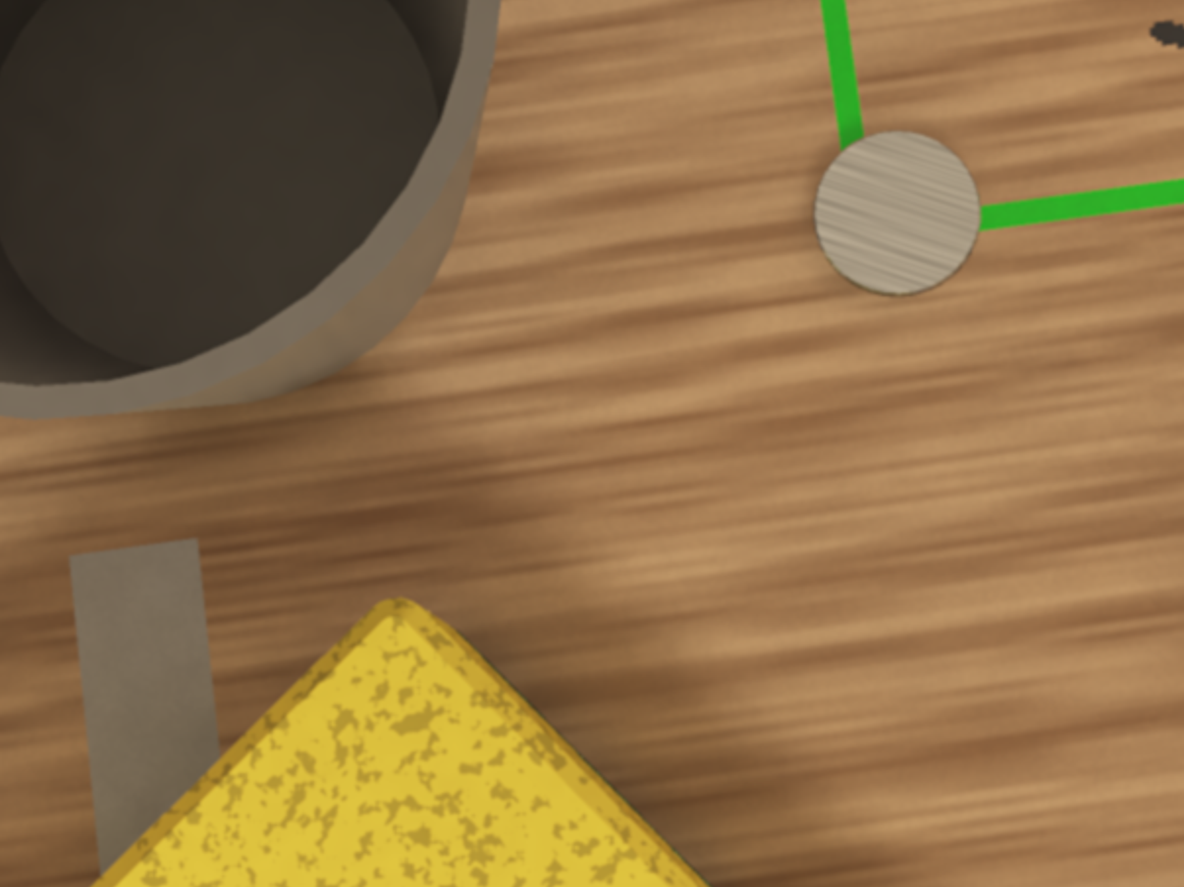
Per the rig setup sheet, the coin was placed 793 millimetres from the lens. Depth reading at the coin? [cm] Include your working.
Depth ≈ 79.3 cm (as stated)
Answer: 79.3 cm
